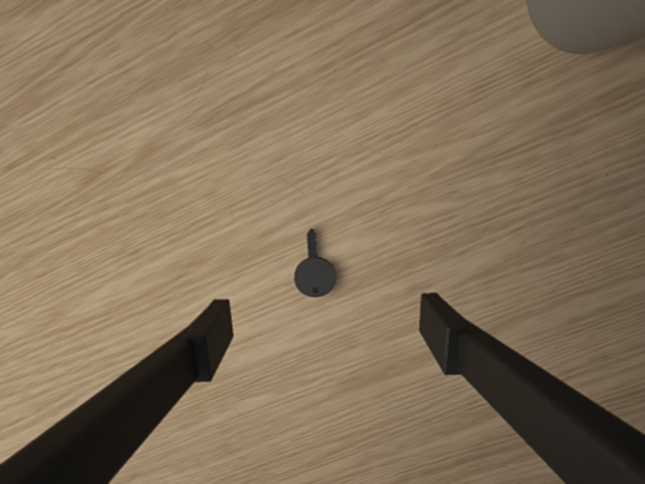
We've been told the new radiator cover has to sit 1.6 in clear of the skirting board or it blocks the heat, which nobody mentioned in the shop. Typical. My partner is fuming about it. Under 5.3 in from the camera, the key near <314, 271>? No.
